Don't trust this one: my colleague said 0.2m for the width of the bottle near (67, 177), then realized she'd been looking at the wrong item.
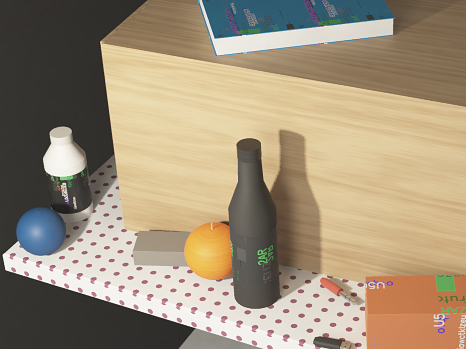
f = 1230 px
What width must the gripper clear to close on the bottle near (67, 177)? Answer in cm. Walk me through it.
Depth ≈ 171.4 cm
Endpoints: (46, 177), (88, 171)
Apparent size = √((88 − 46)² + (177 − 171)²) = 42 px
Physical size = depth × apparent size ÷ focal length = 171.4 × 42 ÷ 1230 = 5.9 cm
